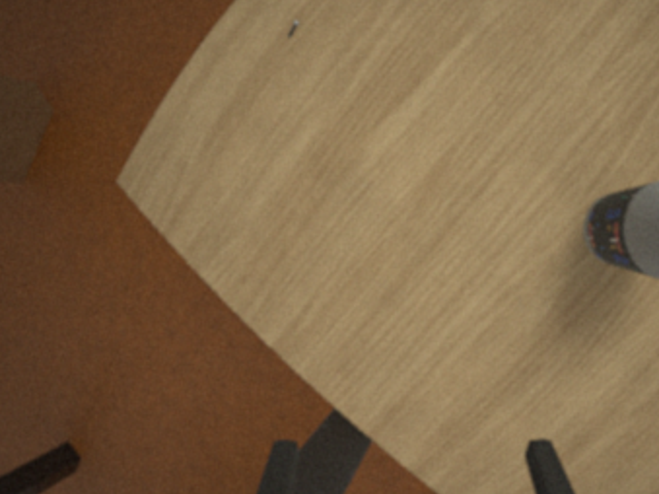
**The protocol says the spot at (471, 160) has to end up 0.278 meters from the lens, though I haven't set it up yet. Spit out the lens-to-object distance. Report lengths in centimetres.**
33.7

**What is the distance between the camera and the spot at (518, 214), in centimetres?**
32.5

